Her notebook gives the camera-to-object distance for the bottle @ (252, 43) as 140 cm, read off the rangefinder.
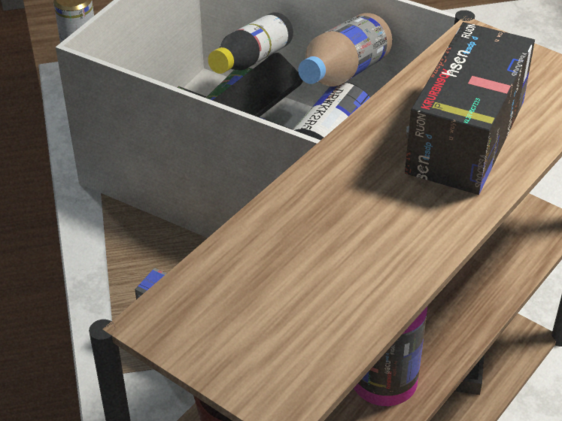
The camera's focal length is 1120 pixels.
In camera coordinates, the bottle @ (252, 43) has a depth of 140 cm.
